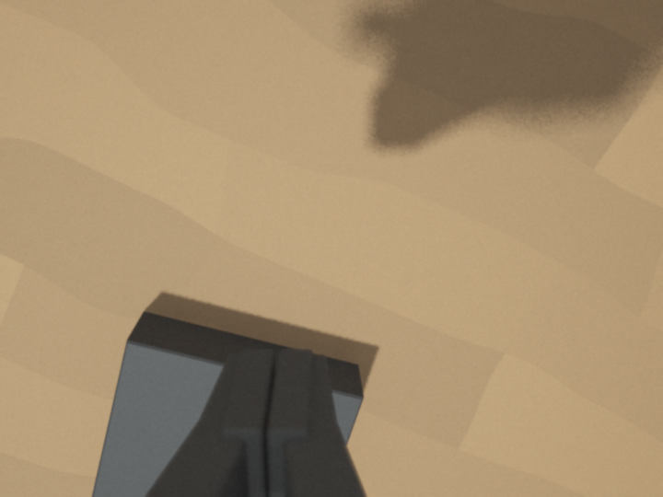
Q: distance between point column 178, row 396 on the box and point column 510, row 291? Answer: ~132mm
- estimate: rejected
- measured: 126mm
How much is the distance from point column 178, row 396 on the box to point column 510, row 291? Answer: 126mm
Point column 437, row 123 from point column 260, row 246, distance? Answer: ~76mm
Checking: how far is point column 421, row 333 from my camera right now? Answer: ~243mm
